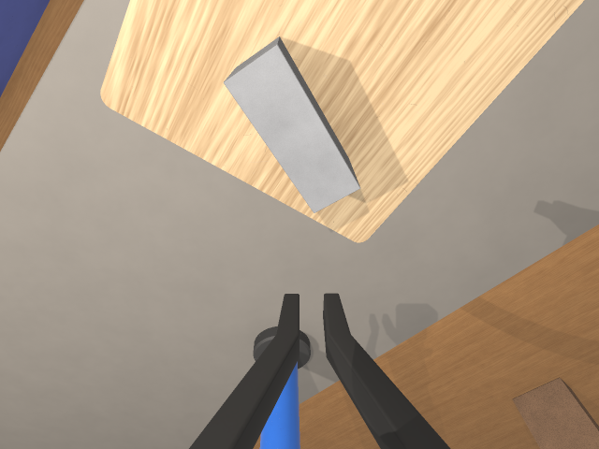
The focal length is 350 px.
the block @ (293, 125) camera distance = 29cm
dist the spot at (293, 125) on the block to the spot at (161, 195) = 20cm
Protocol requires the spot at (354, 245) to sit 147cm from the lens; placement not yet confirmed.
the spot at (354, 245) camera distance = 45cm
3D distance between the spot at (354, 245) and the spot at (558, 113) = 26cm
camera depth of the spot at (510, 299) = 149cm
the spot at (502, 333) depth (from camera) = 161cm
